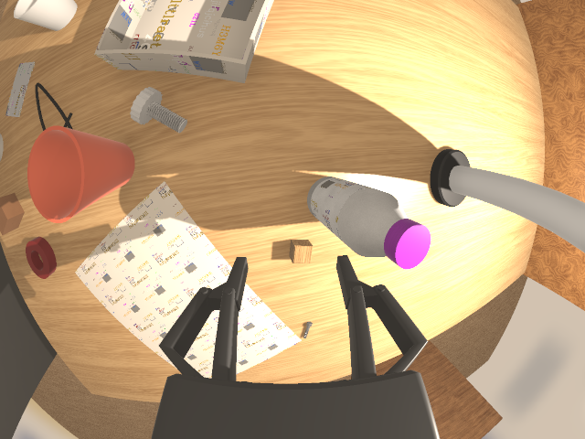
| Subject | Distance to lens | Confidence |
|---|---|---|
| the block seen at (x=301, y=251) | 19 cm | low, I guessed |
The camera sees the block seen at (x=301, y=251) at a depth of 26 cm.
